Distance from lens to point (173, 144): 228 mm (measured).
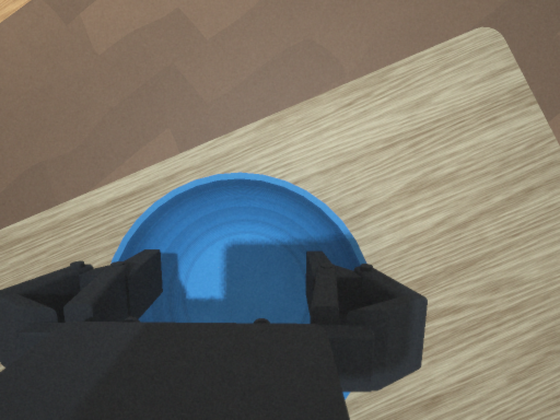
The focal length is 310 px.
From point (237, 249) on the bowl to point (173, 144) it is 91 mm.
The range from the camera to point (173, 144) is 228 mm.
